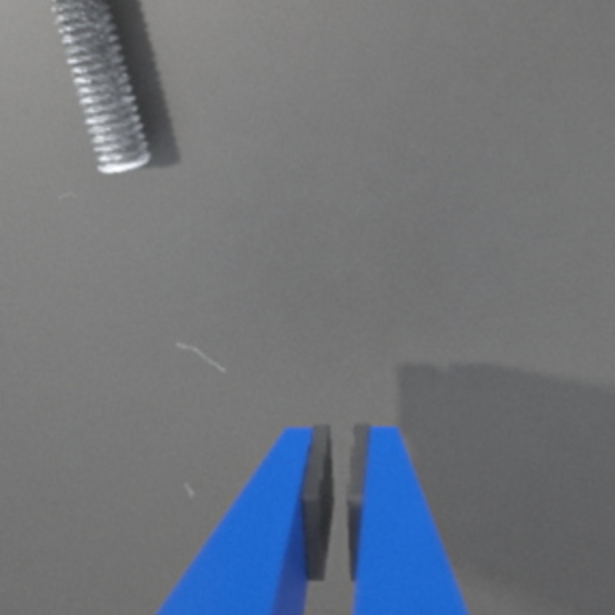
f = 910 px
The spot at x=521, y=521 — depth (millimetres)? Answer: approx. 168 millimetres
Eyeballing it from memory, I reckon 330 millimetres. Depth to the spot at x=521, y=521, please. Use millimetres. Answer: approx. 168 millimetres
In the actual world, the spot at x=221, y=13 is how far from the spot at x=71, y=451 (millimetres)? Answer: approx. 82 millimetres
